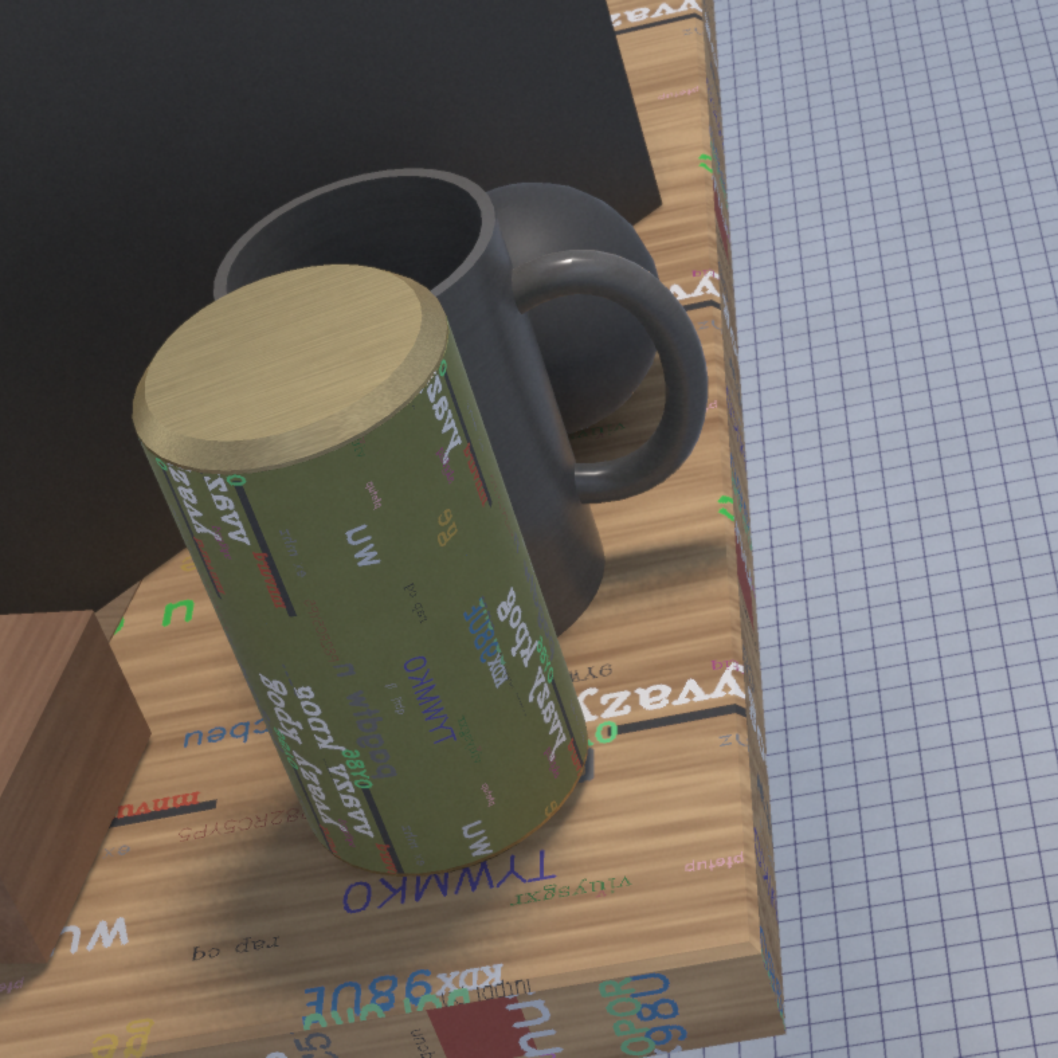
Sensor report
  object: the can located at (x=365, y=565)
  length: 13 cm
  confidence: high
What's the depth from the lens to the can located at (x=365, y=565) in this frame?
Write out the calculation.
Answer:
Physical size: about 13.0 cm (your figure)
Edge pixels: (259, 281), (462, 867)
Size in the image = sqrt((462 - 259)^2 + (867 - 281)^2) = 620 px
Focal length: about 2760 px
Distance = focal length * physical size / size in the image = 2760 * 13.0 / 620 = 57.9 cm
